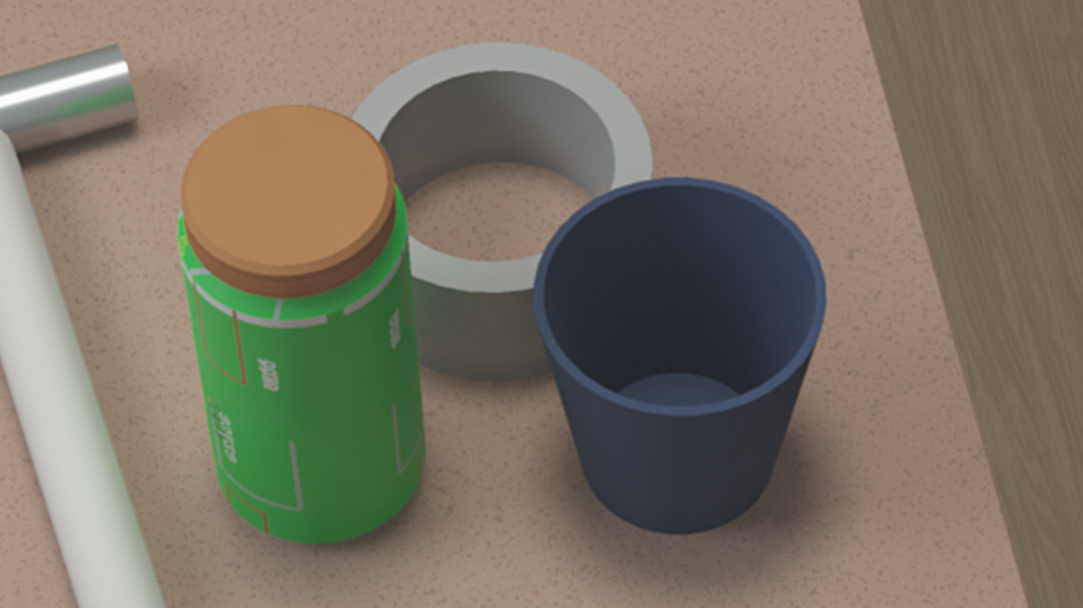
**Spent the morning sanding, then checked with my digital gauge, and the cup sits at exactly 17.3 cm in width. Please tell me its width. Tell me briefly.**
17.3 cm, going by the figure you gave.

